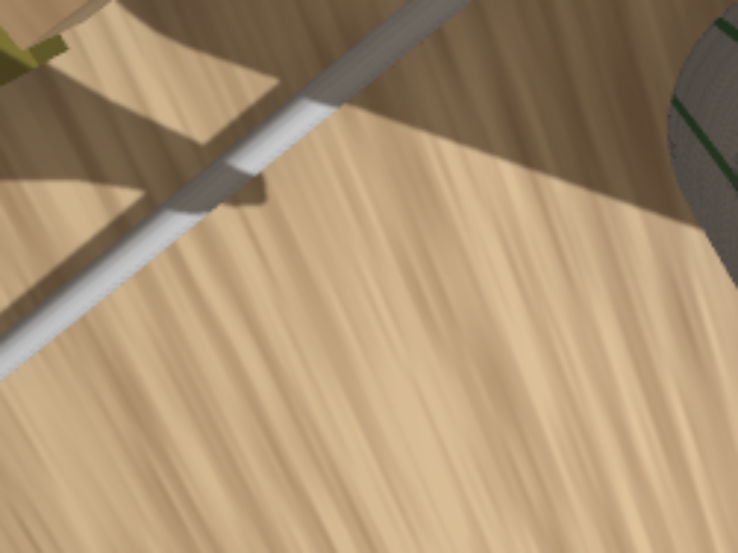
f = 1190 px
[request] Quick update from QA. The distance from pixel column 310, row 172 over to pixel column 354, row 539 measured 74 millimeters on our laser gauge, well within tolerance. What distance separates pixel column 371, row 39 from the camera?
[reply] Depth: 196 millimeters.
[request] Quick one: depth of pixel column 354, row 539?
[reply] The camera is 234 millimeters from pixel column 354, row 539.
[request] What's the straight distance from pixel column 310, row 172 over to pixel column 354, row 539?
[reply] I get 74 millimeters.
